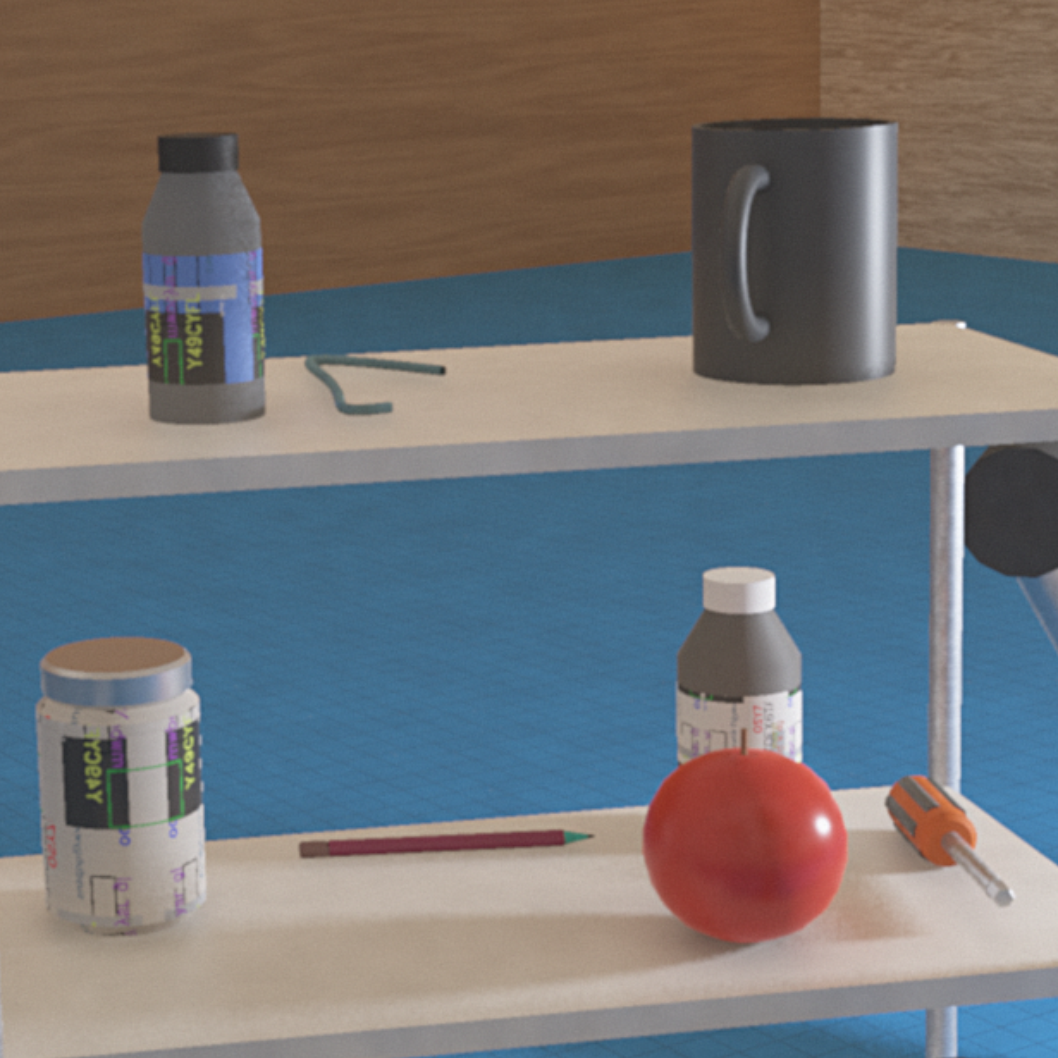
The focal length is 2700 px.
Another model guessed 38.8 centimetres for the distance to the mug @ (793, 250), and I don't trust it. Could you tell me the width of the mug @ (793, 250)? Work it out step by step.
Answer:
Distance from the camera ≈ 105.1 cm
Edges: (692, 251), (895, 251)
Size in the image = 895 − 692 = 203 px
True size = distance from the camera × size in the image / focal length = 105.1 × 203 / 2700 = 7.9 cm
